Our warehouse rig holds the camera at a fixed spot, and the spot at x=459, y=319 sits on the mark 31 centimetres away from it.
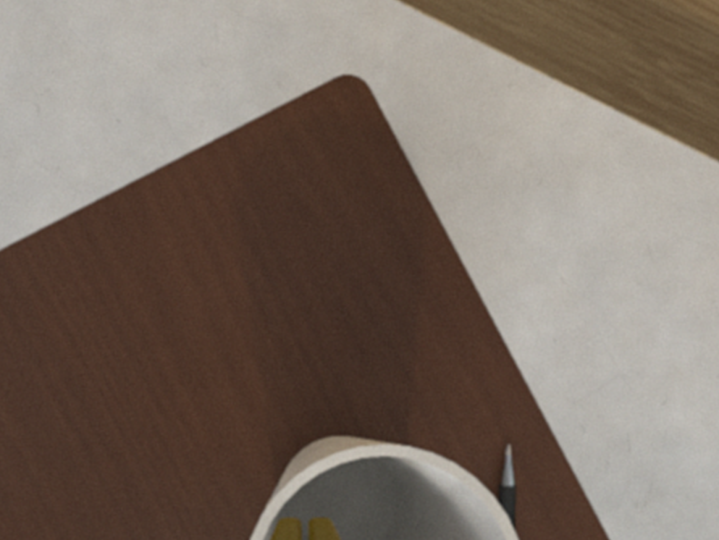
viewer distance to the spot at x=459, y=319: 31 centimetres
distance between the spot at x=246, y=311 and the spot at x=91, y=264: 7 centimetres
